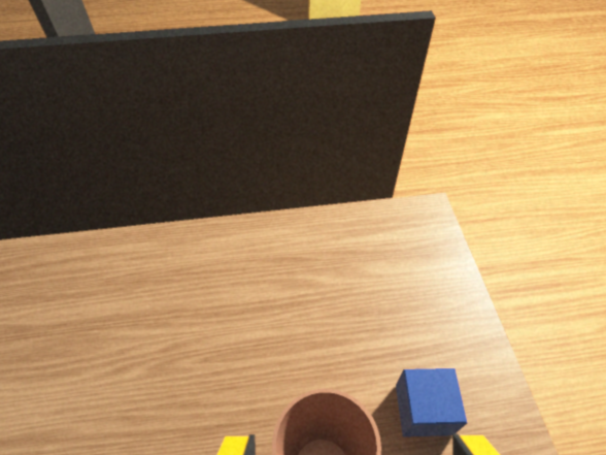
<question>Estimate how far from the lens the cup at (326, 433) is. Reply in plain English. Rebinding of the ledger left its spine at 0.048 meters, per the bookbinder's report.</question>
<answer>Its depth is about 0.43 meters.</answer>
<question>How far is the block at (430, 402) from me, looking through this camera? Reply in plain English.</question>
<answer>Depth: 0.418 meters.</answer>
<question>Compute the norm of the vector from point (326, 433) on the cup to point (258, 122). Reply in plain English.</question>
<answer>About 0.486 meters.</answer>
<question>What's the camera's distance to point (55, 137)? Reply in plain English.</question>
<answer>It's roughly 0.705 meters from the lens.</answer>
